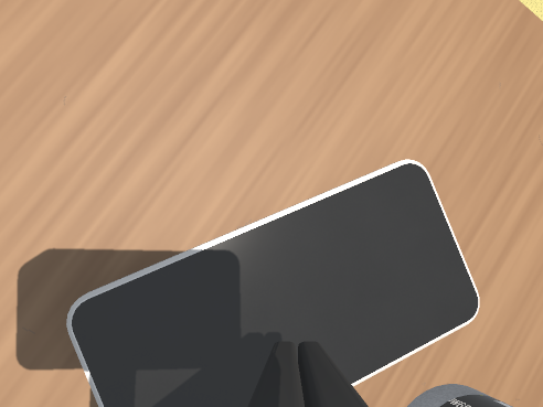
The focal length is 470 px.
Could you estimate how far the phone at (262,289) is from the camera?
~18.3 centimeters

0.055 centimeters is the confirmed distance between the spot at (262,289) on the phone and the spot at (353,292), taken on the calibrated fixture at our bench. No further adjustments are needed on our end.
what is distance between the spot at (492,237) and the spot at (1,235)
~20.7 centimeters

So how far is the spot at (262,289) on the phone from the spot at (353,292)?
Roughly 3.8 centimeters. The 0.055 centimeters figure must have the wrong number or unit.

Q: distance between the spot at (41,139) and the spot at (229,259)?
~8.5 centimeters

